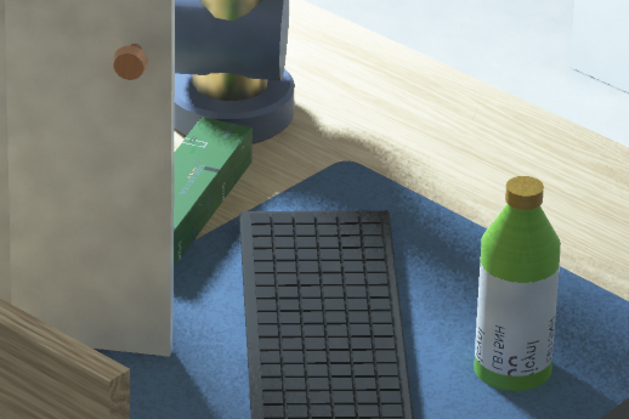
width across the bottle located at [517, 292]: 6cm
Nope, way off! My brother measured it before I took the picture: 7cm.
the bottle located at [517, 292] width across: 7cm
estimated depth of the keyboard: 358cm
